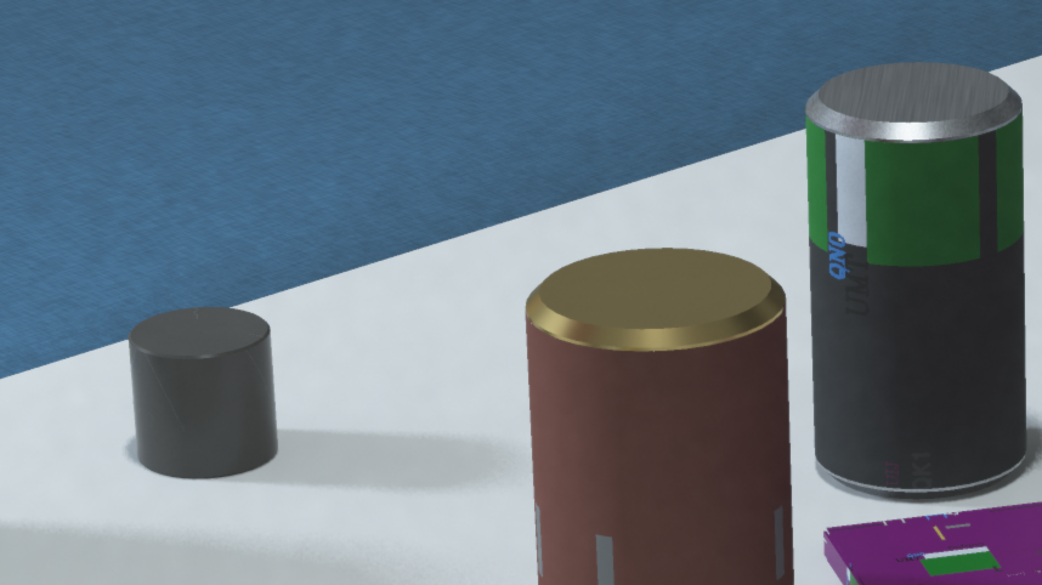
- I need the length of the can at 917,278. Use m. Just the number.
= 0.13
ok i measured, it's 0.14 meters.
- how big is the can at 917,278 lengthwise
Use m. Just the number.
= 0.14
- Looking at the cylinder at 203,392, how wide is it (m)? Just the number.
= 0.05
